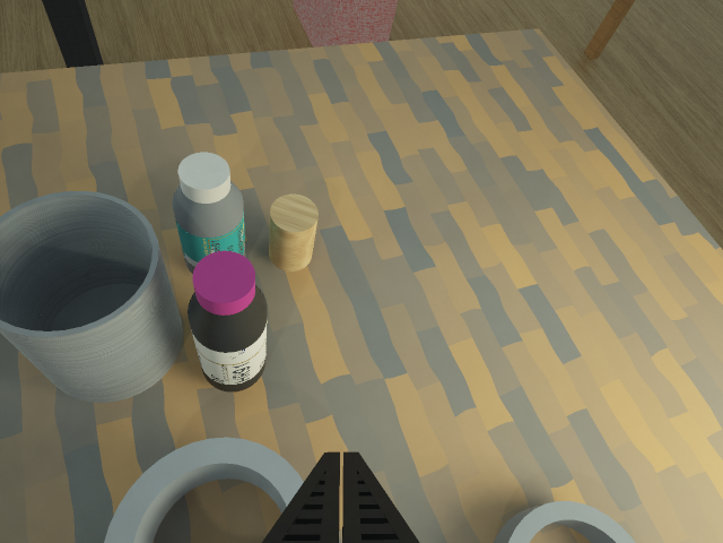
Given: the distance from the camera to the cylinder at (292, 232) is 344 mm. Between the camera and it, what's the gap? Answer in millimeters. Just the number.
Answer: 344
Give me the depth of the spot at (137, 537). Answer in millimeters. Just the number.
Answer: 245
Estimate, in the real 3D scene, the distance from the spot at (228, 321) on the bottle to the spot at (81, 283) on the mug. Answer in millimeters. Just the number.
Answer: 146
